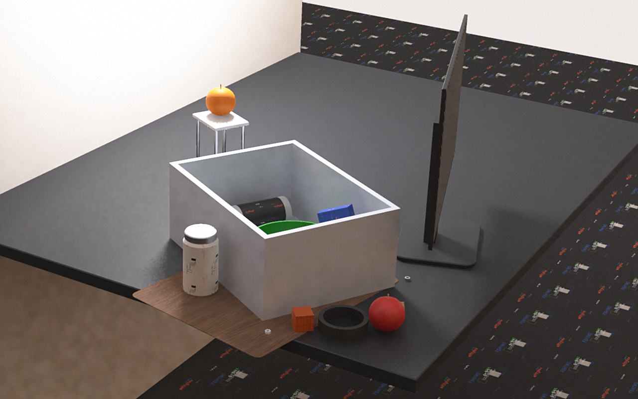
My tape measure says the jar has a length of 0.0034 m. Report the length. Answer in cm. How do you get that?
0.0034 m can't be right, so I'll go by the picture.
Distance from the camera: about 237.1 cm
Endpoints: (200, 224), (200, 297)
Apparent span = 297 - 224 = 73 px
Focal length: about 1240 px
True span = distance from the camera * apparent span / focal length = 237.1 * 73 / 1240 = 14.0 cm
